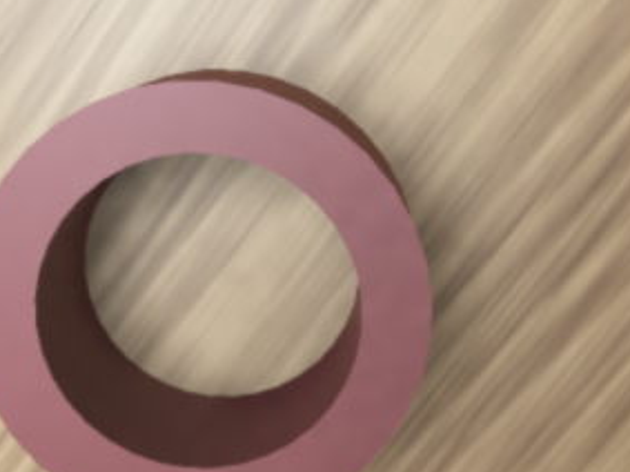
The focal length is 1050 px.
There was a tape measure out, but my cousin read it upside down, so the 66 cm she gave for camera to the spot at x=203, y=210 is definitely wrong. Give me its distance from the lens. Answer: approx. 29 cm
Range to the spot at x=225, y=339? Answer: approx. 30 cm
